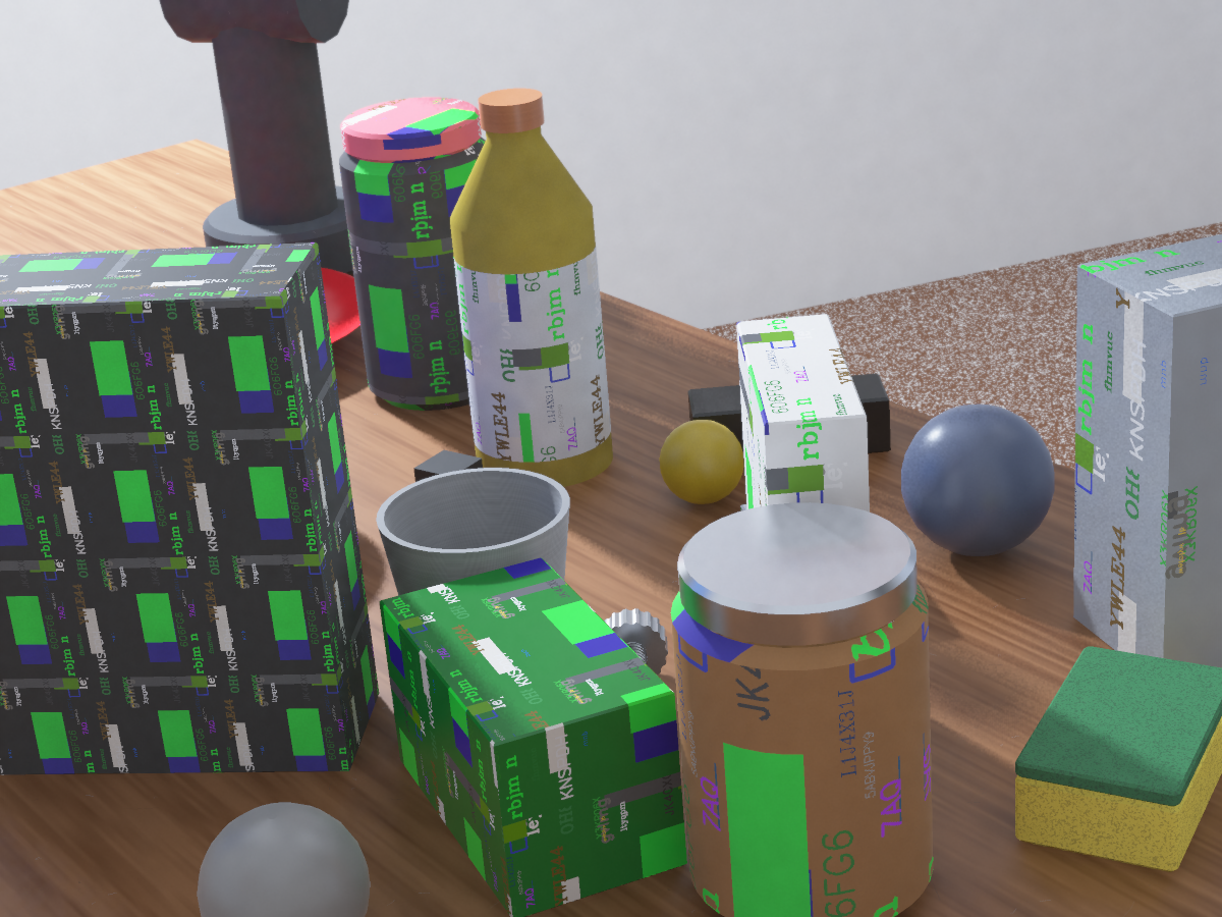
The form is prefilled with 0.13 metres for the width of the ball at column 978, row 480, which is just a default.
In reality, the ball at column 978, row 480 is 0.065 metres wide.
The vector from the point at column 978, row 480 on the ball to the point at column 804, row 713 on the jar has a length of 0.273 metres.
